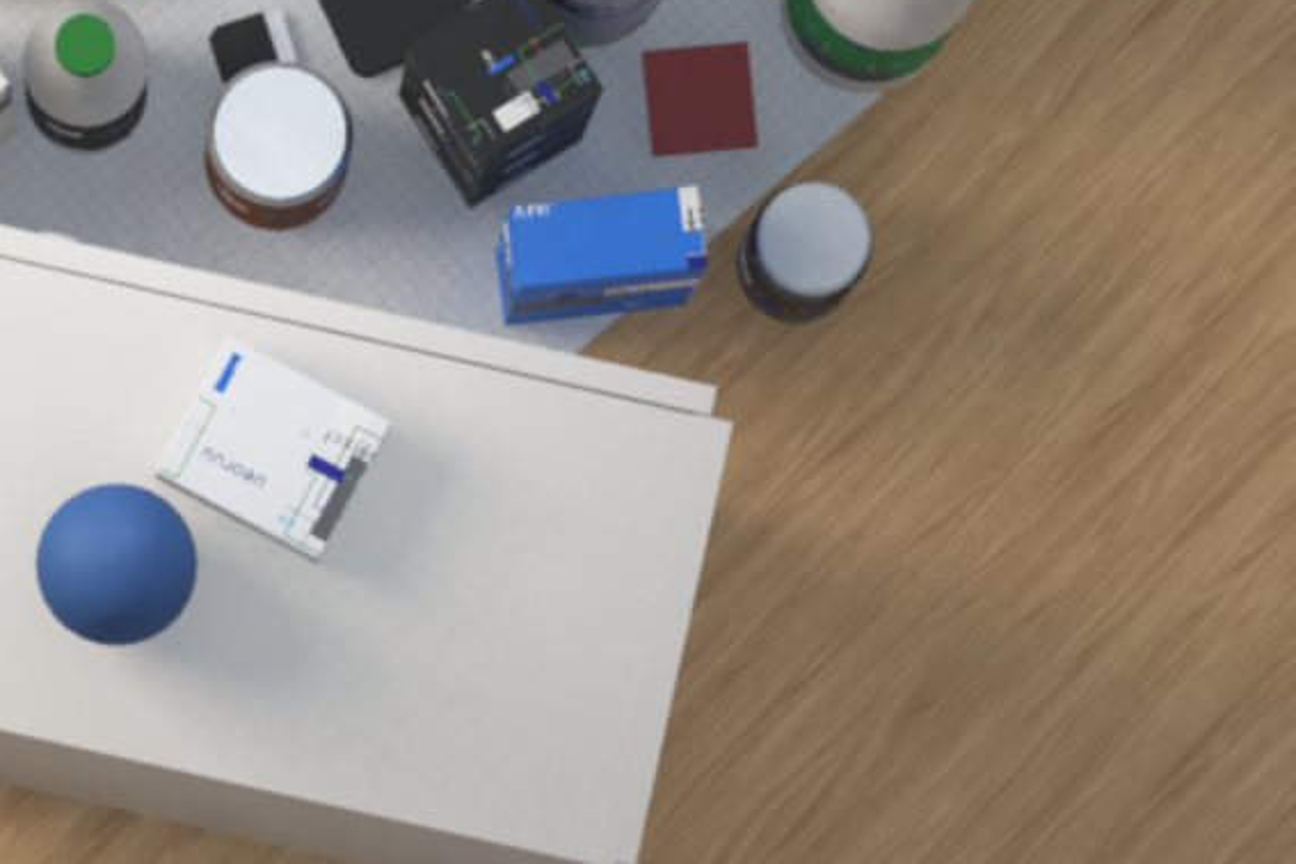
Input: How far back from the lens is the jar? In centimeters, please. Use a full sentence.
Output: The jar is at a depth of 409 centimetres.
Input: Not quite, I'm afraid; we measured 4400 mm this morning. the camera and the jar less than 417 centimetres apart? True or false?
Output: false
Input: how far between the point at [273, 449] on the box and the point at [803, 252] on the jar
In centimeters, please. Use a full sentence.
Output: Measured point to point, the point at [273, 449] on the box and the point at [803, 252] on the jar are 53 centimetres apart.
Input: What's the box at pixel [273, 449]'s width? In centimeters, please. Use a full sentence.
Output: Measured across, the box at pixel [273, 449] comes to 9 centimetres.
